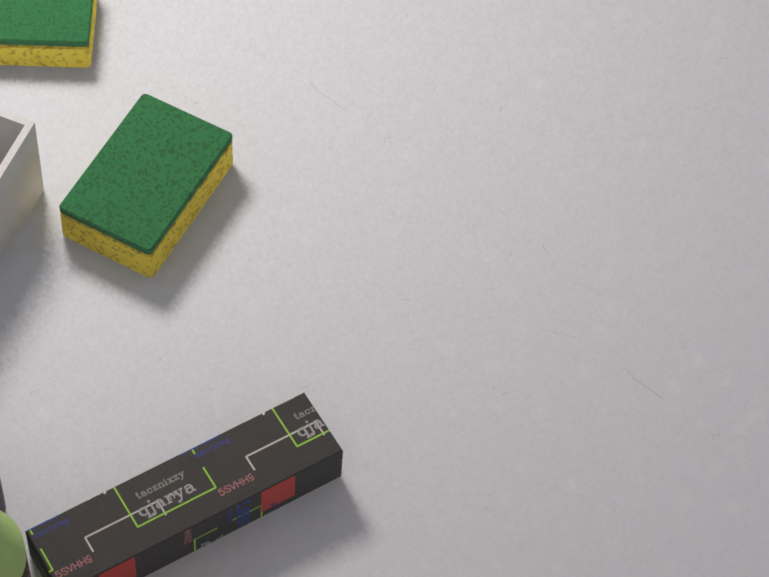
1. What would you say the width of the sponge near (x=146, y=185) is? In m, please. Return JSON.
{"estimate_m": 0.08}
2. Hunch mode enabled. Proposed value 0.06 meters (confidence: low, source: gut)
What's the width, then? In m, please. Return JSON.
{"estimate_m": 0.08}
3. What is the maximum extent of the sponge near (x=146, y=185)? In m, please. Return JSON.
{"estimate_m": 0.11}
